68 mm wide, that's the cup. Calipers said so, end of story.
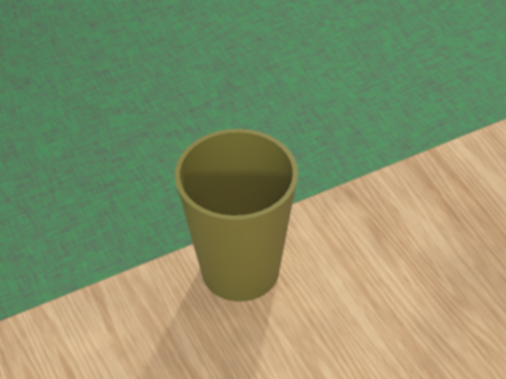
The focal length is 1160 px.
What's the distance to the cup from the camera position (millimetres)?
771
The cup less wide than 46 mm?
No.
